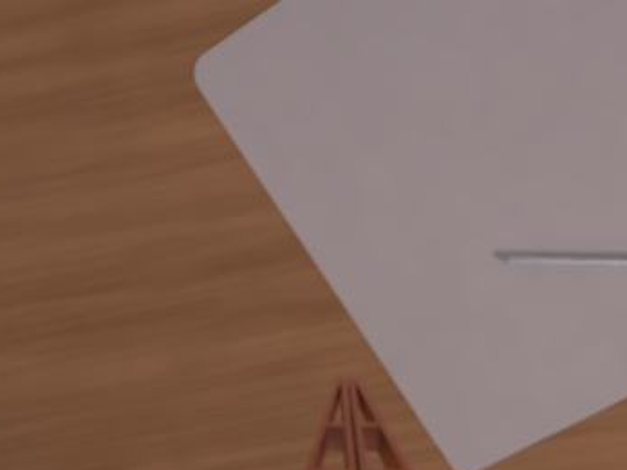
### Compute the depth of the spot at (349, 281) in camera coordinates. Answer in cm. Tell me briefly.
Estimated at 26.3 cm.

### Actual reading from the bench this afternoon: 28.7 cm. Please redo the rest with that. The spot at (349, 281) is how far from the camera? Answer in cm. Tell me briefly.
According to the information above, 28.7 cm.

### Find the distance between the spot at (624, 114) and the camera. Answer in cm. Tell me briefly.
26.5 cm.

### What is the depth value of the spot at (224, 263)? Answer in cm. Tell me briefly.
That's 28.5 cm.

